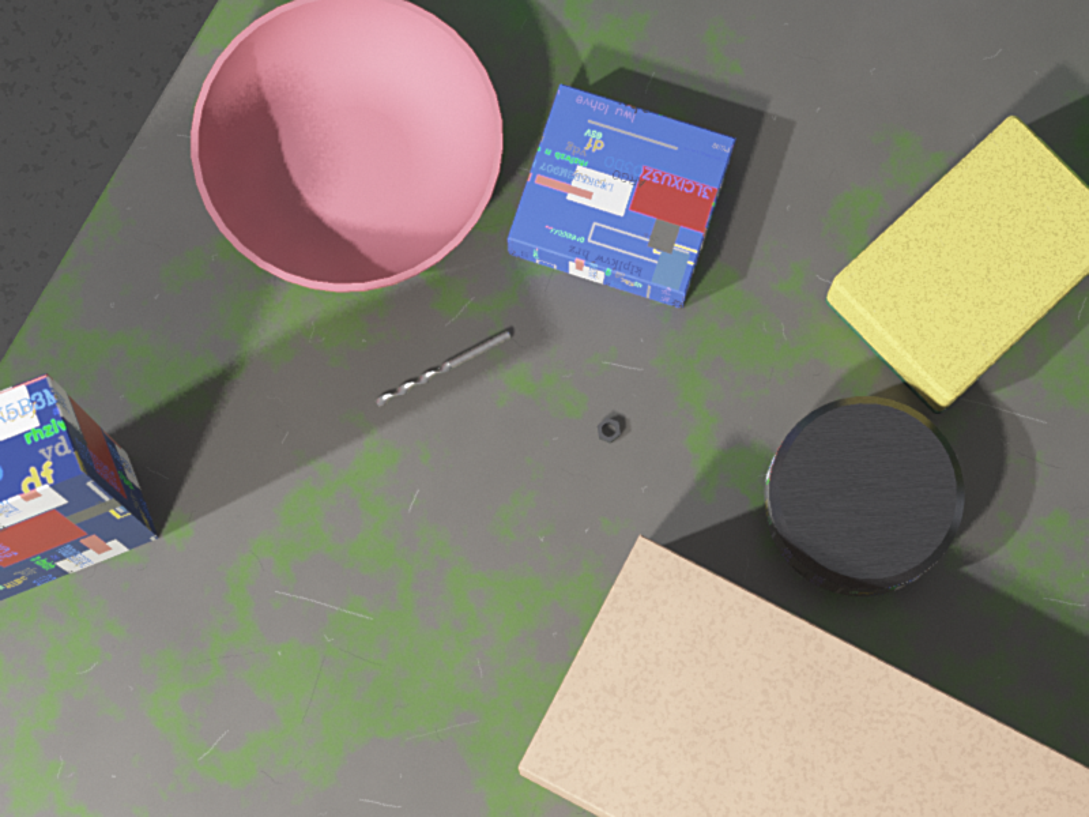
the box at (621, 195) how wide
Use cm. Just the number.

8.2

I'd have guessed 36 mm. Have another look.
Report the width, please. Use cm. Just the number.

8.2

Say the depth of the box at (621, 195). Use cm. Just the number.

110.6

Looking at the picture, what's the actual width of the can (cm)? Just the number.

8.7

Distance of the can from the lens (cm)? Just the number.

107.3

